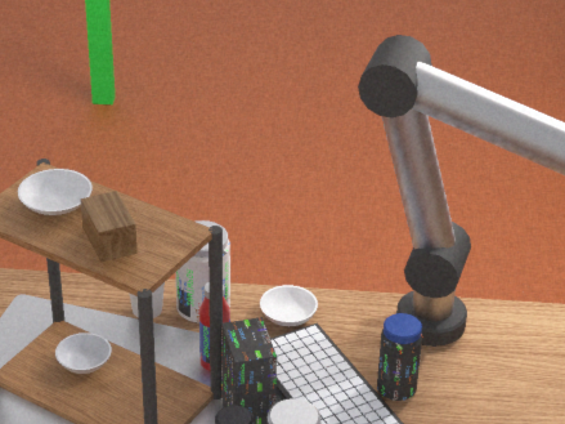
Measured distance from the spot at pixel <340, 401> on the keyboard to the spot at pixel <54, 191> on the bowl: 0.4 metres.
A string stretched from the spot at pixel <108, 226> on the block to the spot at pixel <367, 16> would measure 2.4 metres.
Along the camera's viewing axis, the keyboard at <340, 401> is 1.6 metres out.
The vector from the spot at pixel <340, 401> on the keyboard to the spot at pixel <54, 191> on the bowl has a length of 0.4 metres.
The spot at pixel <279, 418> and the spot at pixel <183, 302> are 0.3 metres apart.
